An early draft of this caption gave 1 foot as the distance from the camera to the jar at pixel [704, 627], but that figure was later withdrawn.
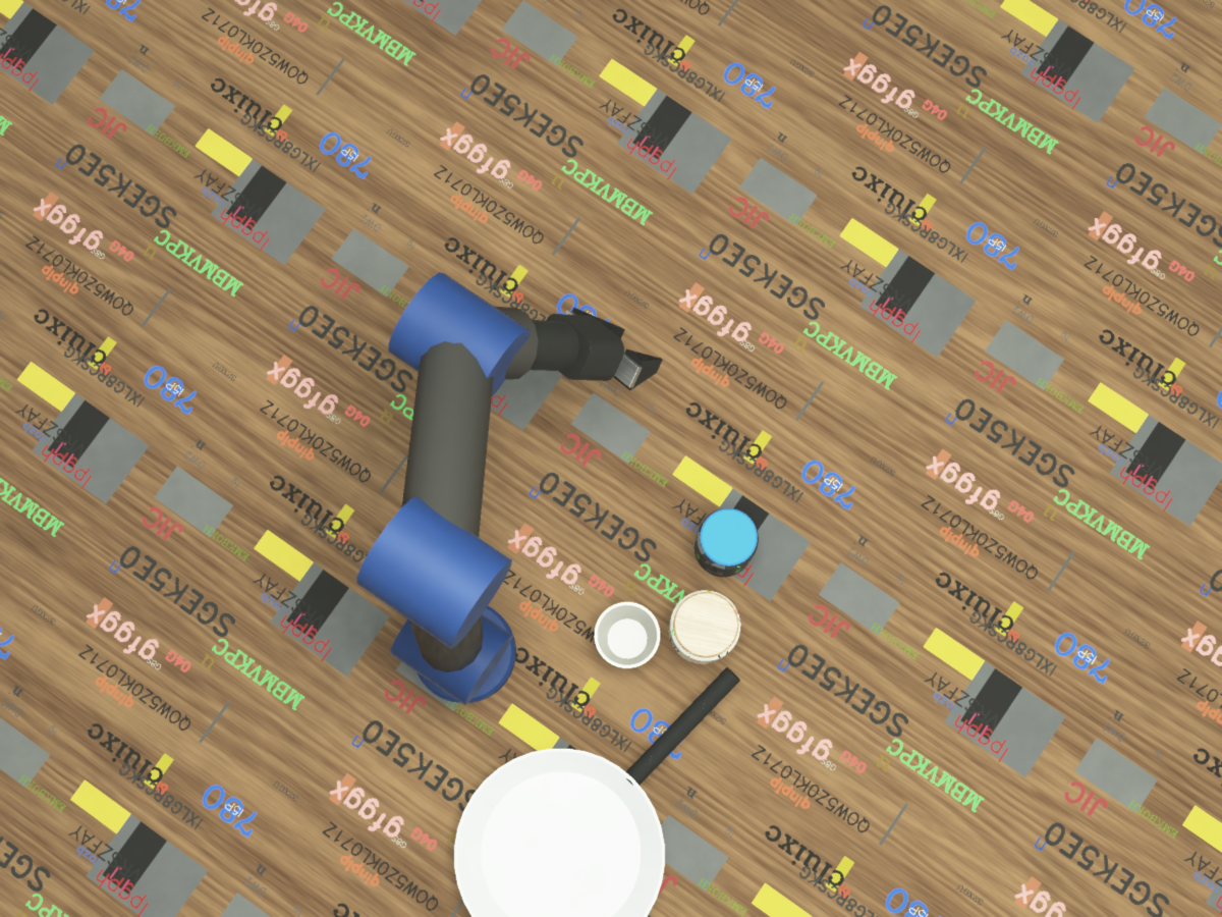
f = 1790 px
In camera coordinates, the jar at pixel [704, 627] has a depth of 7 feet.
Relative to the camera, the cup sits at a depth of 7 feet.
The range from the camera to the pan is 7 feet.
